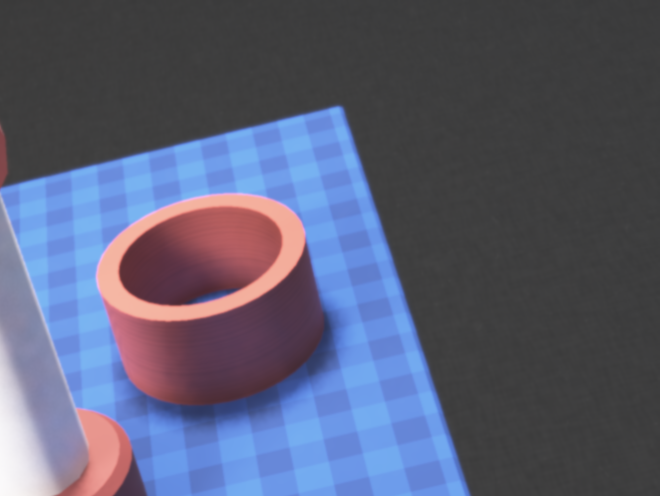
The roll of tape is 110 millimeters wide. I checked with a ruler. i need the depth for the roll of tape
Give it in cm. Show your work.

True size = 11.0 cm (from the question)
Edge pixels: (112, 332), (312, 267)
Size in the image = √((312 − 112)² + (332 − 267)²) = 210 px
Focal length ≈ 1700 px
Distance from the camera = focal length × true size / size in the image = 1700 × 11.0 / 210 = 89.0 cm
